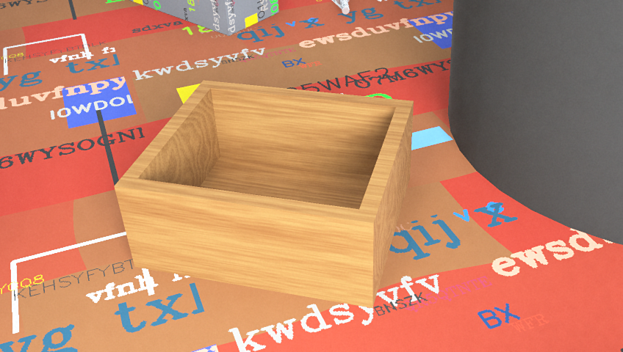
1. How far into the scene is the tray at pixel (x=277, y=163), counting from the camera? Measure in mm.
318 mm
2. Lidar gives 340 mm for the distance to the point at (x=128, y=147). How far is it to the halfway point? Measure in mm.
170 mm
